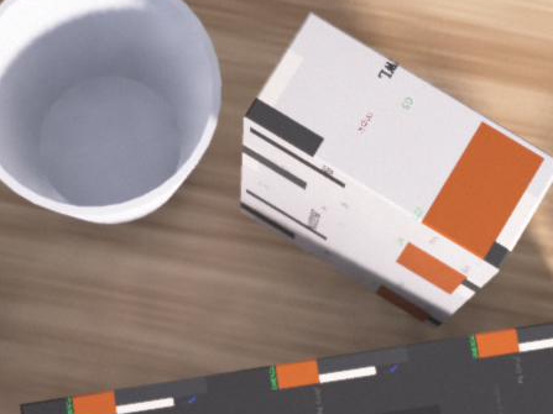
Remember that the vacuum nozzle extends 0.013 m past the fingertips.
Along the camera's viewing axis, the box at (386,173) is 0.56 m out.
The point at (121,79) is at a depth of 0.74 m.
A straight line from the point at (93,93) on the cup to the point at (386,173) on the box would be 0.21 m long.
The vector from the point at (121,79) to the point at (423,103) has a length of 0.21 m.
